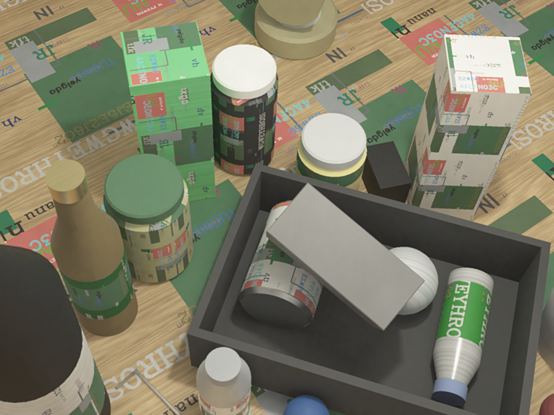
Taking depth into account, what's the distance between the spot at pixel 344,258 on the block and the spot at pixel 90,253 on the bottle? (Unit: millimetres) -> 214 mm.
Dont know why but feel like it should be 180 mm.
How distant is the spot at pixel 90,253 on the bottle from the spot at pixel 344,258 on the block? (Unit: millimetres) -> 214 mm.
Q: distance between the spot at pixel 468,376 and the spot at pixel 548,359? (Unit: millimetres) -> 98 mm.
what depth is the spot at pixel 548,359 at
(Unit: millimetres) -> 754 mm.
